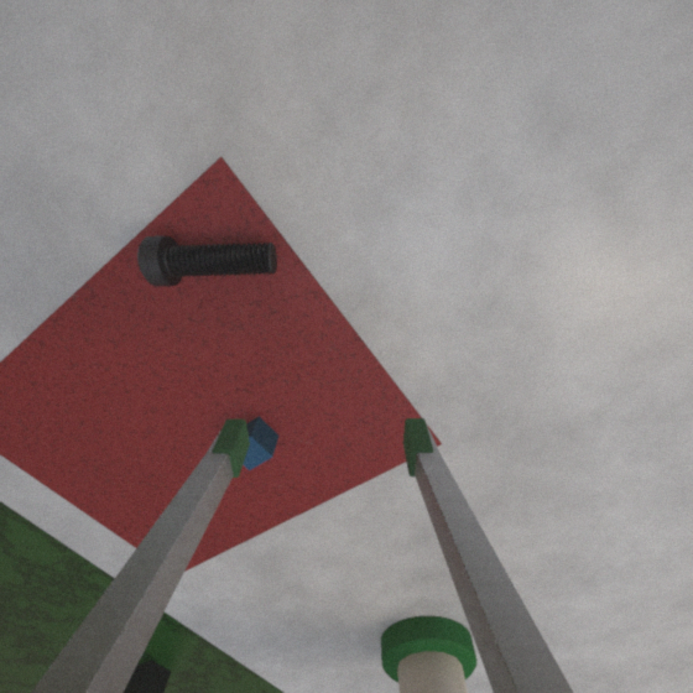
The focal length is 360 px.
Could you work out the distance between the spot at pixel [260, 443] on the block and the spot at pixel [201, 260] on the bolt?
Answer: 115 mm
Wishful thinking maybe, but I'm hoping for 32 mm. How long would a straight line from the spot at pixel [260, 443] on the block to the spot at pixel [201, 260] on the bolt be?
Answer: 115 mm
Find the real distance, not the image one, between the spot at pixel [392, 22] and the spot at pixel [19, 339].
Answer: 265 mm
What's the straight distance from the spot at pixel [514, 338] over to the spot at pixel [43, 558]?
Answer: 2246 mm
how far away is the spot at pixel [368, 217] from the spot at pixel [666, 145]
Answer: 140 mm
